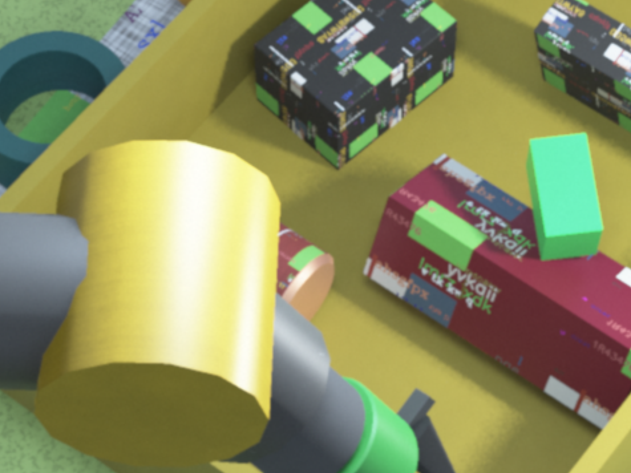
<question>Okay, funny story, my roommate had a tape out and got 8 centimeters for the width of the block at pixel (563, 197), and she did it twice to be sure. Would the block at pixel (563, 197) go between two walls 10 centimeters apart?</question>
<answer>yes</answer>
